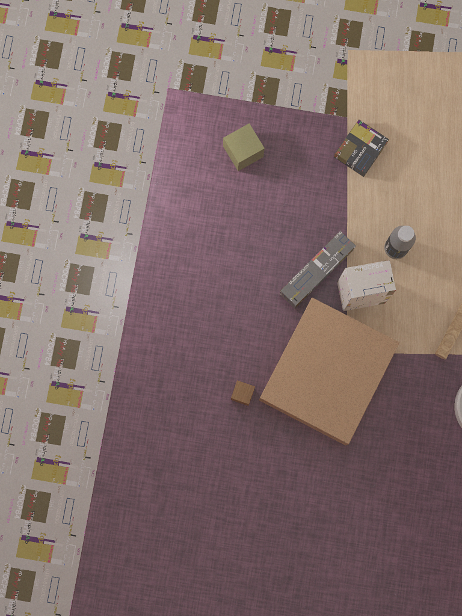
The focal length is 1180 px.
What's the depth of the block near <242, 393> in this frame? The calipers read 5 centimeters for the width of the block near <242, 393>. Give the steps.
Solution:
Physical size = 5.0 cm (given)
Edges: (234, 390), (251, 396)
Size in pixels = √((251 - 234)² + (396 - 390)²) = 18 px
Distance = focal length × physical size / size in pixels = 1180 × 5.0 / 18 = 327.8 cm
